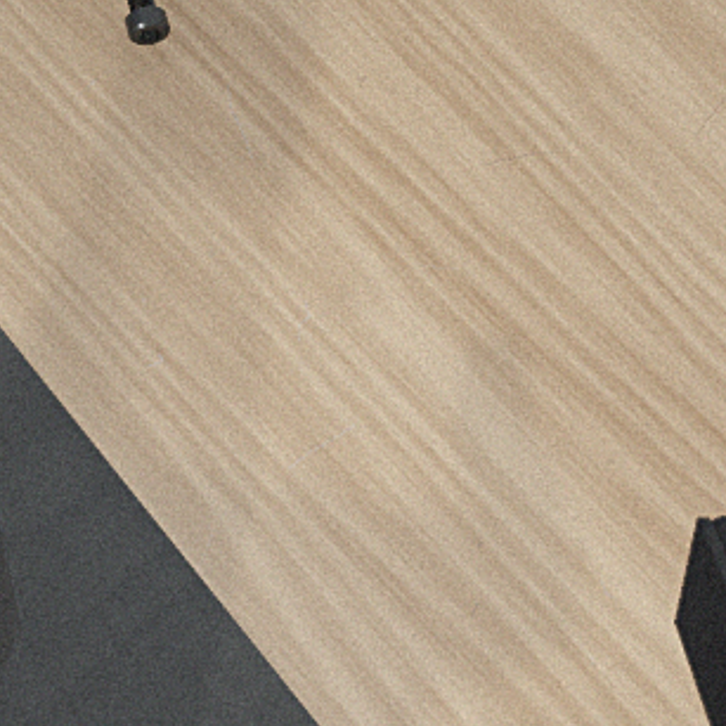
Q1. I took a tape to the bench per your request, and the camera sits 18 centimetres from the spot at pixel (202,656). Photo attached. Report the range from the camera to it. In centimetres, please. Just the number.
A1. 18

